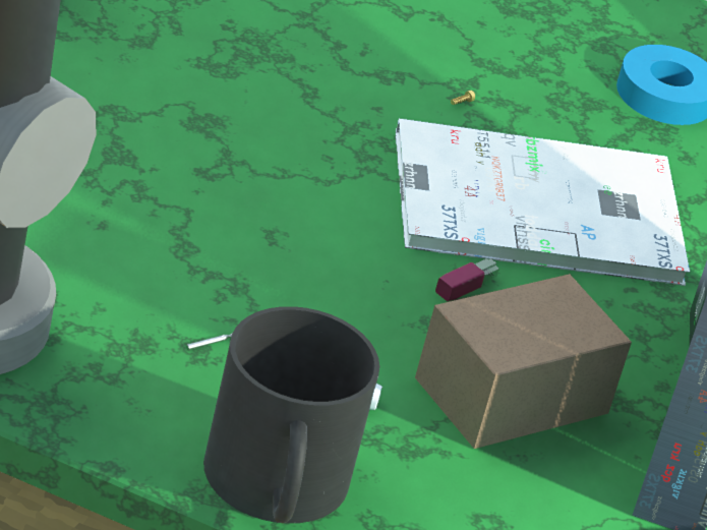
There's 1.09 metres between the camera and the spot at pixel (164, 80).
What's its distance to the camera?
It's 1.09 metres away.

